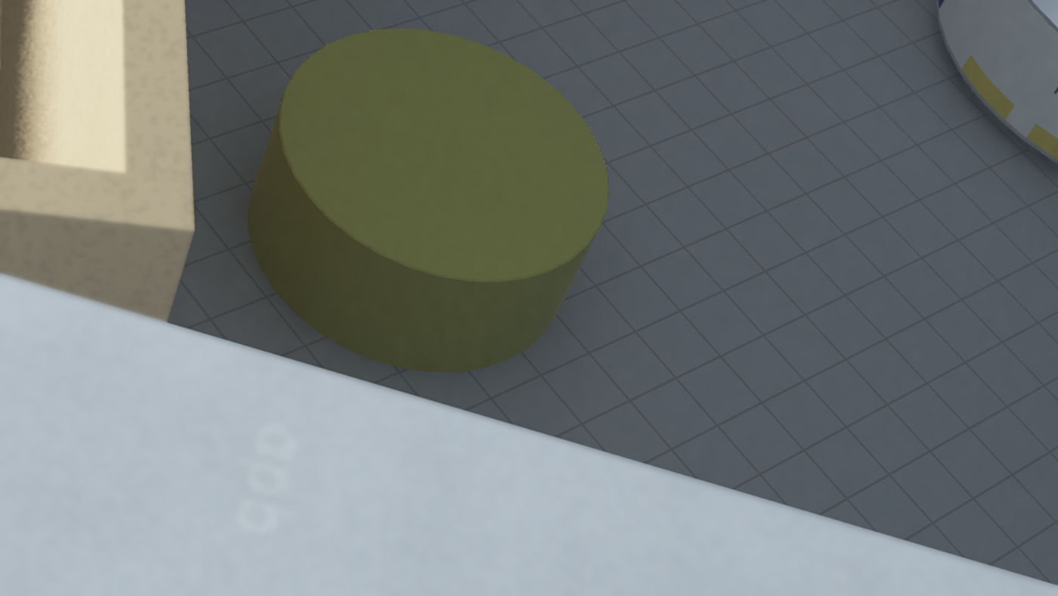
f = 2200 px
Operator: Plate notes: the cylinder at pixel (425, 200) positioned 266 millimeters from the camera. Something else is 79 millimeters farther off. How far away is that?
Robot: 345 millimeters.
